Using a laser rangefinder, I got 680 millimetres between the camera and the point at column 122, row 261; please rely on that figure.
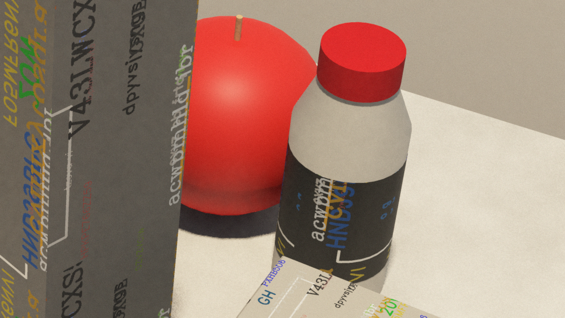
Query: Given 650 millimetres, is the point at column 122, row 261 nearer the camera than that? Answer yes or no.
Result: no
